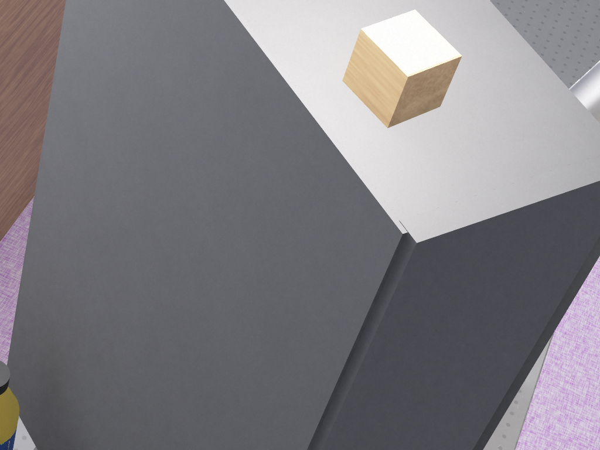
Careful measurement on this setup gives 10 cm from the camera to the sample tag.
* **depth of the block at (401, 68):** 83 cm
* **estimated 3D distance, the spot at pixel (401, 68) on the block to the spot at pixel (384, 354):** 18 cm
